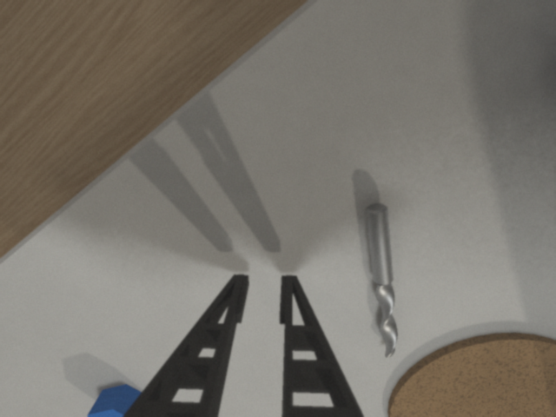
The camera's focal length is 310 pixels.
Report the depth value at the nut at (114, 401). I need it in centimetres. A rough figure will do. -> Around 15cm.
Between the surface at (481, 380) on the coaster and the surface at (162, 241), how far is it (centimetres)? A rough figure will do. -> Around 16cm.
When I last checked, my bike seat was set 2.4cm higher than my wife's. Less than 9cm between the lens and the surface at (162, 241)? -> No.
